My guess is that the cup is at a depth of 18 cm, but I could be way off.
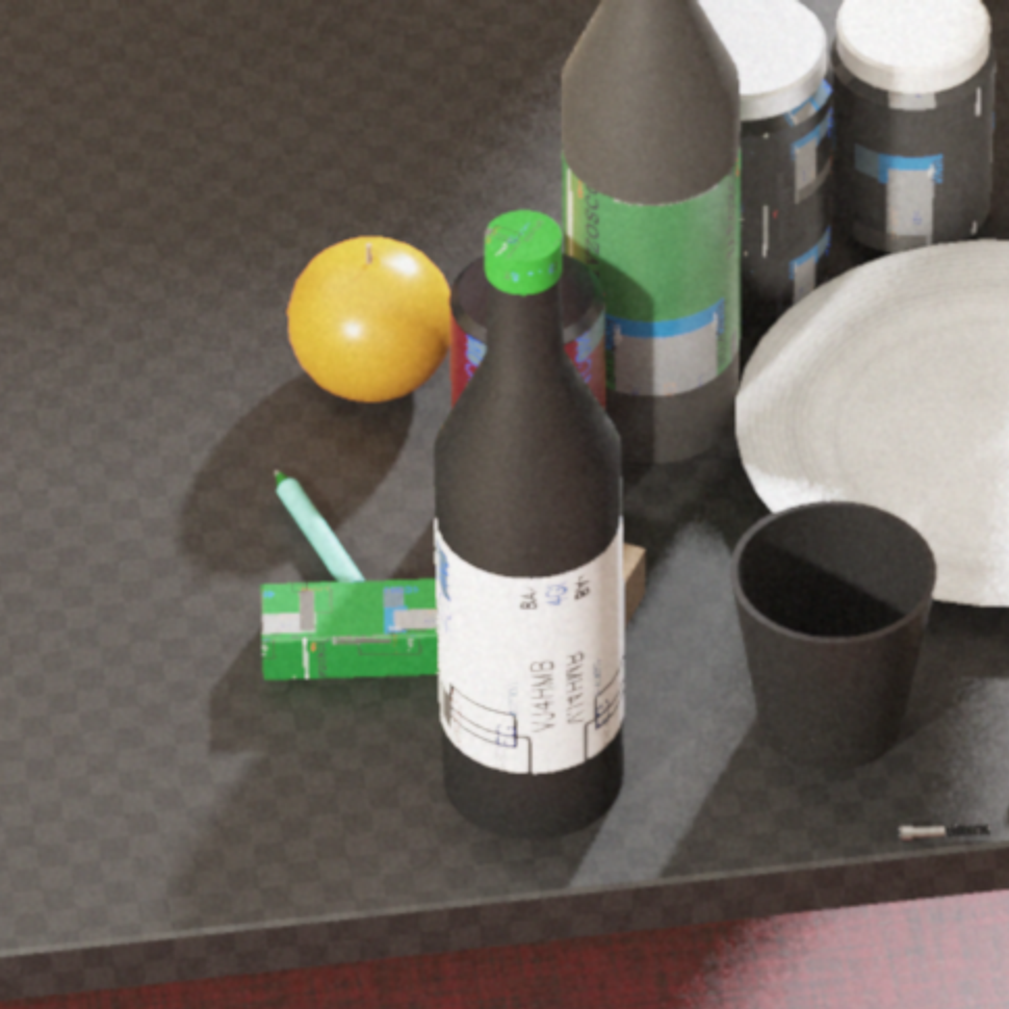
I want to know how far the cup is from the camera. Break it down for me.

Actual size ≈ 11.2 cm
Opposite edges: (788, 760), (850, 501)
Apparent size = √((850 - 788)² + (760 - 501)²) = 266 px
Focal length ≈ 8190 px
Distance = focal length × actual size / apparent size = 8190 × 11.2 / 266 = 344.8 cm
